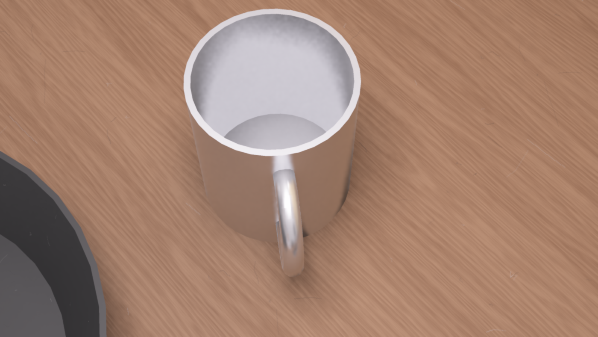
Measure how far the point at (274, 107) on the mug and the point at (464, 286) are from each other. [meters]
Estimated: 0.142 meters.
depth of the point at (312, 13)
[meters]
About 0.518 meters from the camera.
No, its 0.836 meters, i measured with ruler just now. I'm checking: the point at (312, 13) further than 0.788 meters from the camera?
Yes
